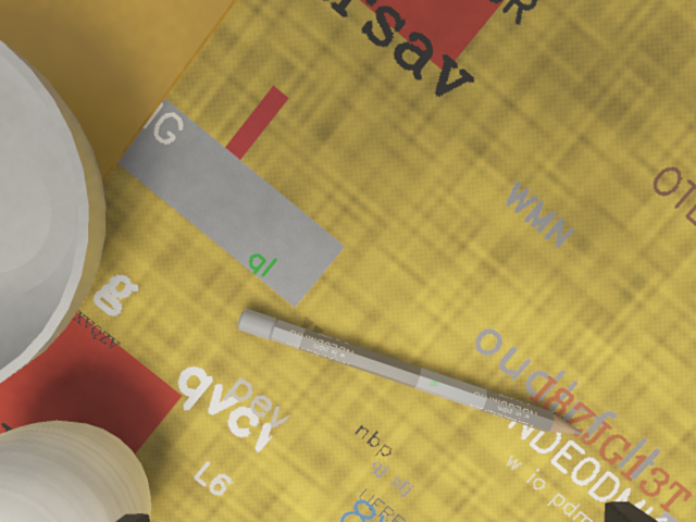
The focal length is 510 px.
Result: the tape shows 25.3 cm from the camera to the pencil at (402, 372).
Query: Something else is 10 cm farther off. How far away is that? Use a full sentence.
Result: That comes to 35.3 cm.
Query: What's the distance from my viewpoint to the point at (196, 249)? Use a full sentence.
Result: The point at (196, 249) has a depth from the camera of 26.6 cm.
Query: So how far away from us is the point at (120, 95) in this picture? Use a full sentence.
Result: The depth of the point at (120, 95) is 25.8 cm.
